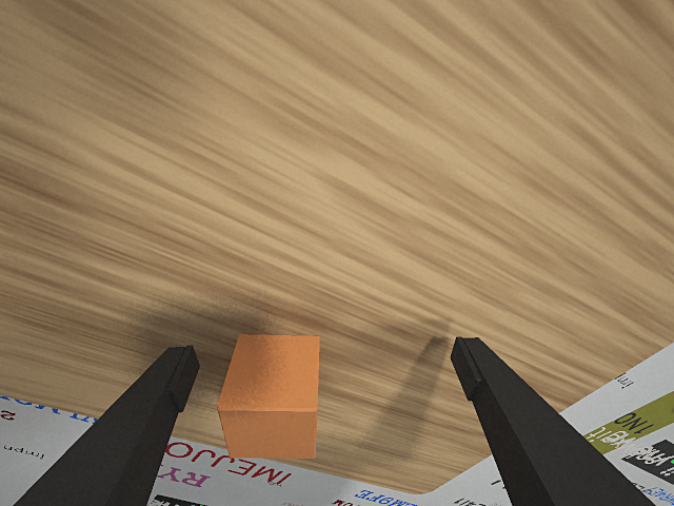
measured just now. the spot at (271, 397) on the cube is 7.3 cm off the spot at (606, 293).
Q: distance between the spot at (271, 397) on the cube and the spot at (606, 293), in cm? 7.3 cm
